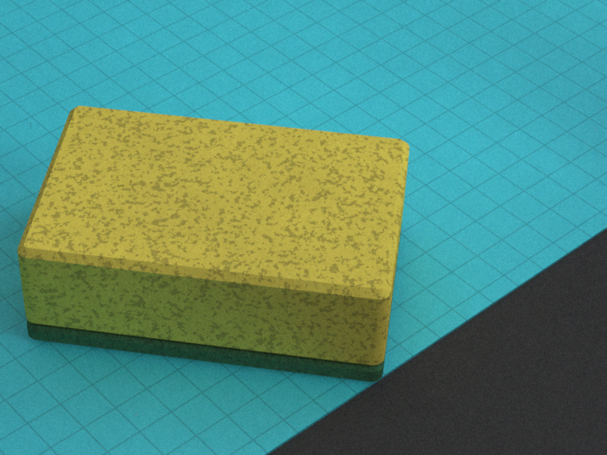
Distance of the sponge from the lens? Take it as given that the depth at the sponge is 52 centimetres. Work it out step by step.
Distance from the camera = 52.0 cm (from the question)
So the depth is 52.0 cm.
